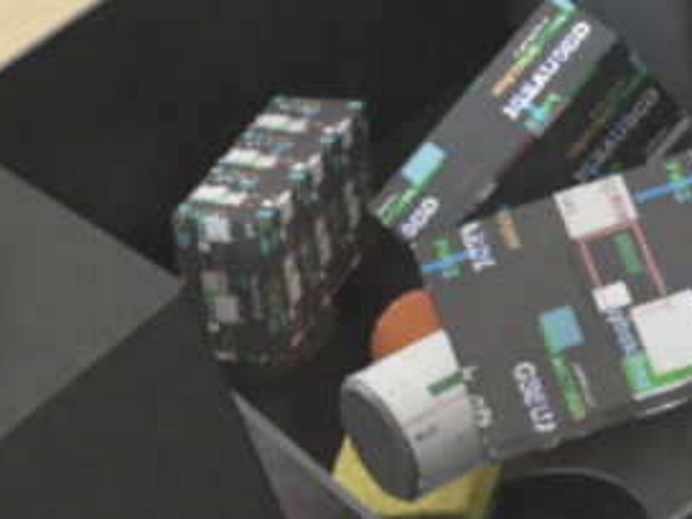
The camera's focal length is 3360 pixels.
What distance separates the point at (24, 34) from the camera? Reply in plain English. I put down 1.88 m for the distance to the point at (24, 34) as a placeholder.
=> The z-distance from the camera to the point at (24, 34) is 3.88 m.
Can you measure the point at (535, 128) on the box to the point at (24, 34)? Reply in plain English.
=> Taking depth into account, the point at (535, 128) on the box and the point at (24, 34) are 2.05 m apart.
